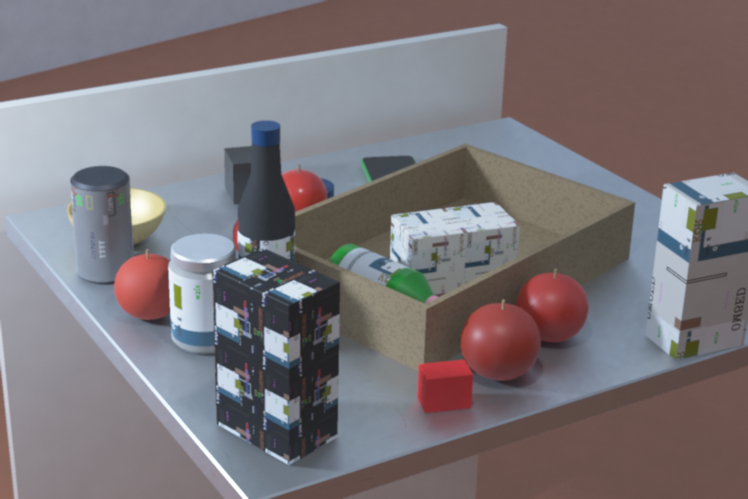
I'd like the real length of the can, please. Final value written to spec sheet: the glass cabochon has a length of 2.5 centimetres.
13 centimetres.
